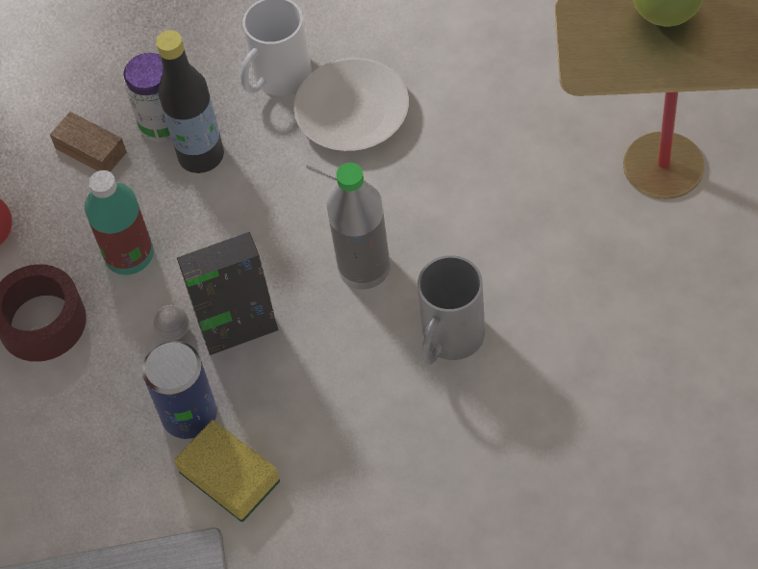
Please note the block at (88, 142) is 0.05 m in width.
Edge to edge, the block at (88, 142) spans 0.05 m.
